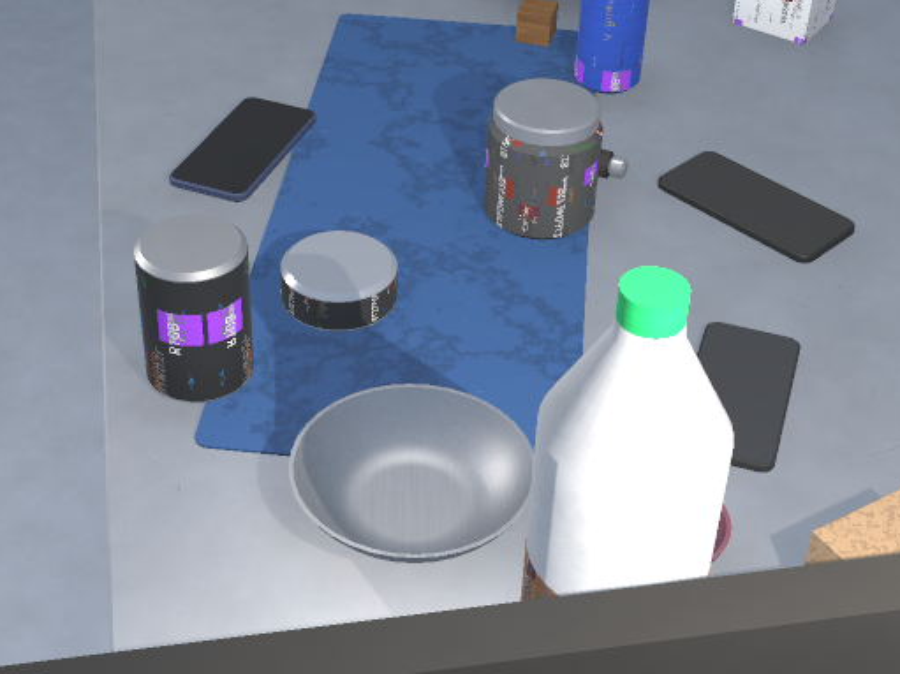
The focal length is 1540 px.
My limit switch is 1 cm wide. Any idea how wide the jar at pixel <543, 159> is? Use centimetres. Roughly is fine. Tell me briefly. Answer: I'd put it at 9 cm.
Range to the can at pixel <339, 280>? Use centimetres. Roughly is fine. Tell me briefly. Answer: Close to 110 cm.
